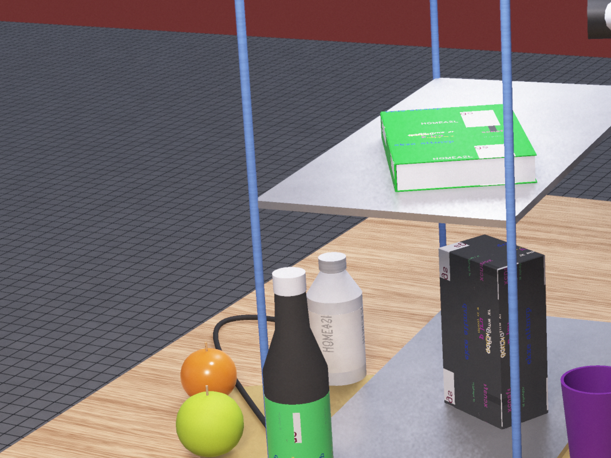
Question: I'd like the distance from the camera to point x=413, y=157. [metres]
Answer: 1.7 m

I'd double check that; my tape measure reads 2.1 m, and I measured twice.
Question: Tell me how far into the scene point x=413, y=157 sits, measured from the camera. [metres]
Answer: 2.1 m

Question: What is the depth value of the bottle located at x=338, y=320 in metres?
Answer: 2.44 m

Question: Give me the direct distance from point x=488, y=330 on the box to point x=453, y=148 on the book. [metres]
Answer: 0.26 m

